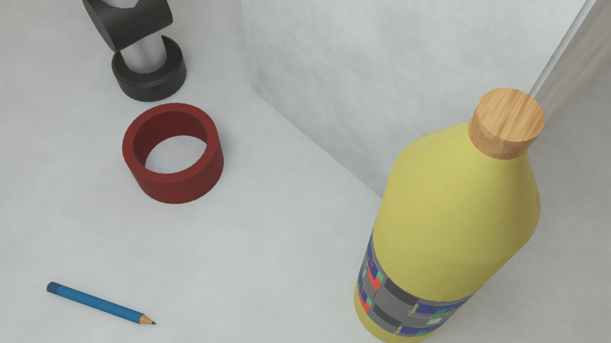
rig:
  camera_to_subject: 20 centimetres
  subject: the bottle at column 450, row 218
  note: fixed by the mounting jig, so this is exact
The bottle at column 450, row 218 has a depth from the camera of 20 centimetres.
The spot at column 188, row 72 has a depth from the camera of 47 centimetres.
